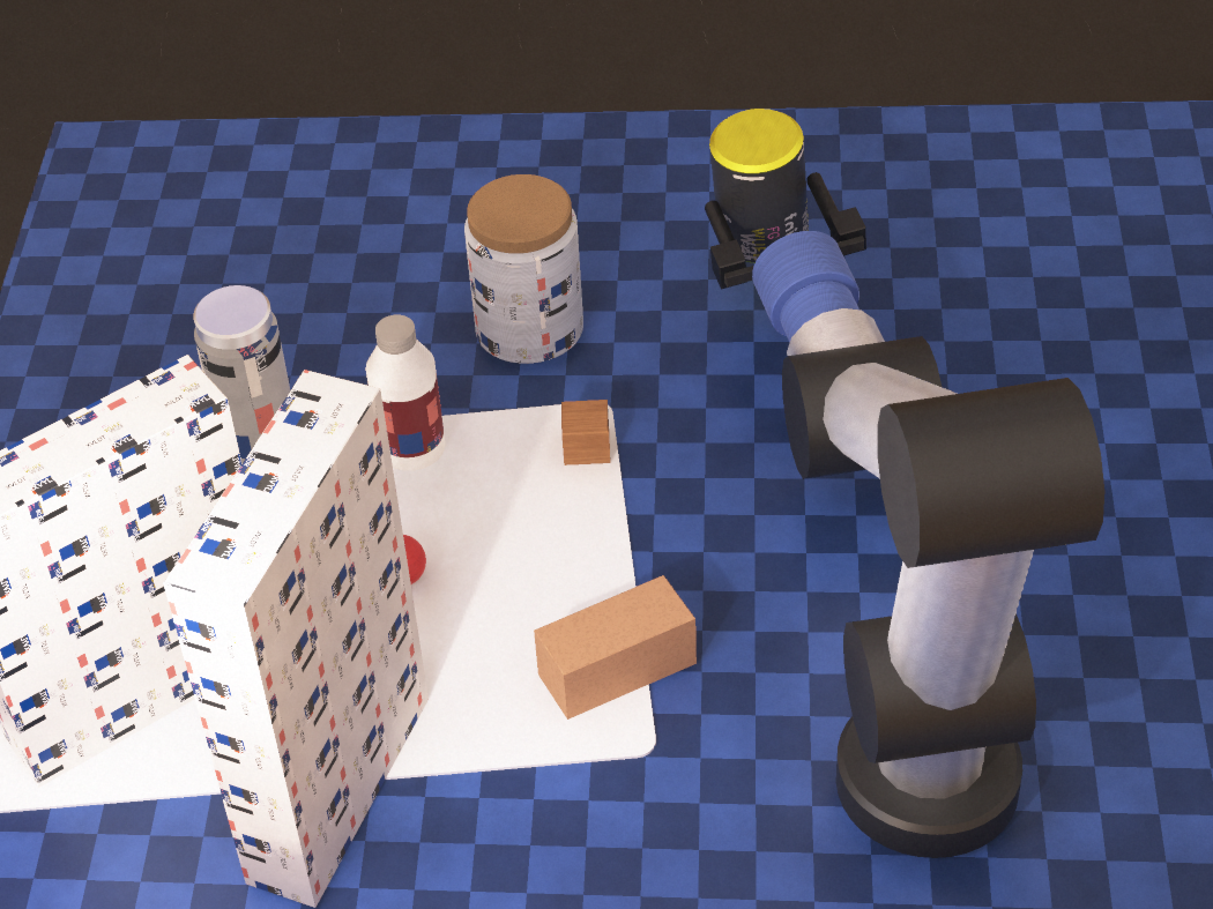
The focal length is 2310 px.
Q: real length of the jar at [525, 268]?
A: 0.15 m
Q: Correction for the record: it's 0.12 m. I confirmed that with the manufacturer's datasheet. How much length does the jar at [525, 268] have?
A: 0.12 m
